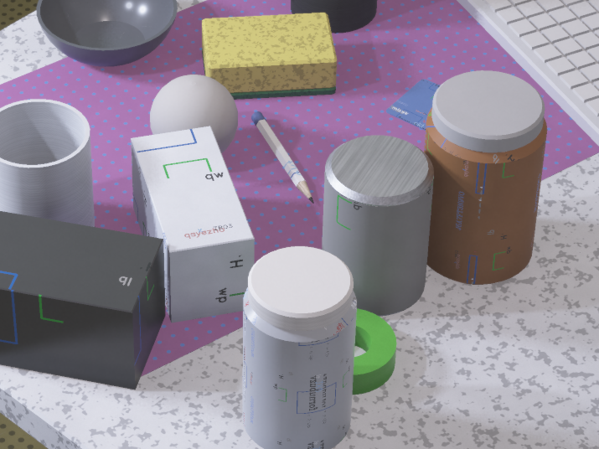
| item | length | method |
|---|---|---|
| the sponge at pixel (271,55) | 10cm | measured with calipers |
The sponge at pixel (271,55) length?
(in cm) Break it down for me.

Actual size ≈ 10.0 cm (your figure)
No estimate is needed, so the answer is 10.0 cm.
